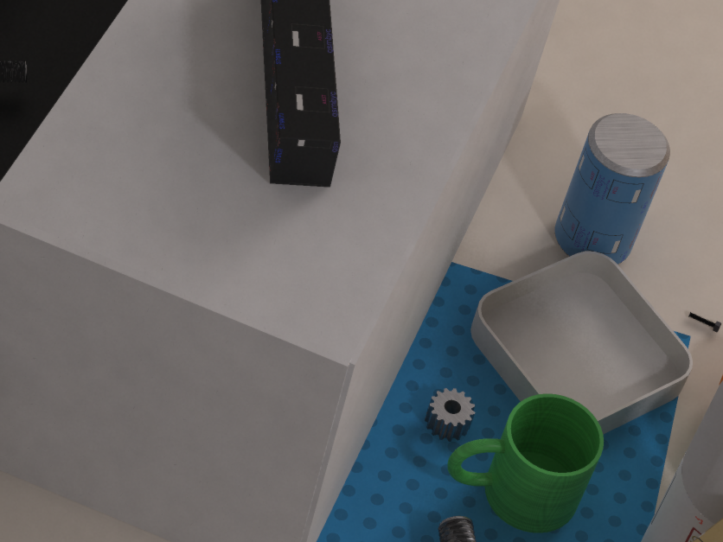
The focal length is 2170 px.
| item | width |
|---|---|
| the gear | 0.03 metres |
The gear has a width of 0.03 metres.
